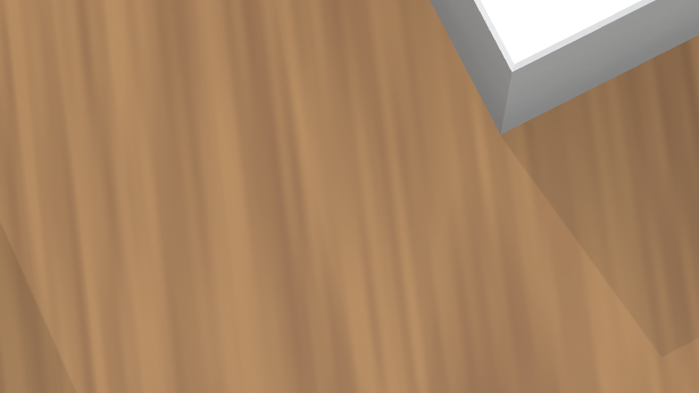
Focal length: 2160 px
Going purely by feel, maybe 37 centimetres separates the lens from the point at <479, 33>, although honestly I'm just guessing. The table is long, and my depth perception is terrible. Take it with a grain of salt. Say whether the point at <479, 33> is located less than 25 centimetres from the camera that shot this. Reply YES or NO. NO.
